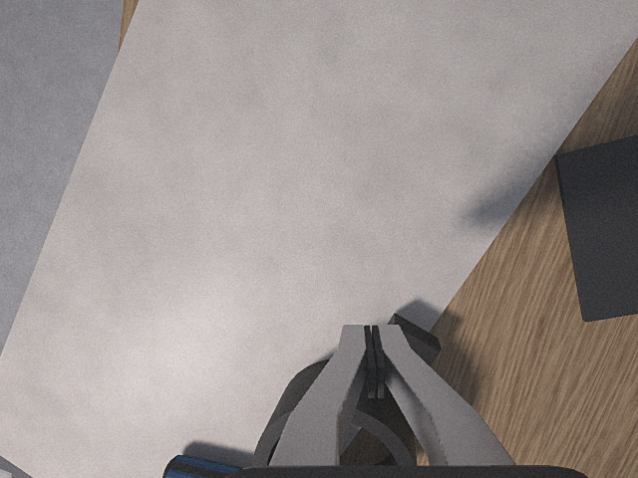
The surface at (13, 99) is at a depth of 1137 mm.
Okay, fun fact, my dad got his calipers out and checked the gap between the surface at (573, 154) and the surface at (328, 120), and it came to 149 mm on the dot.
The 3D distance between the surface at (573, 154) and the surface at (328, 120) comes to 149 mm.
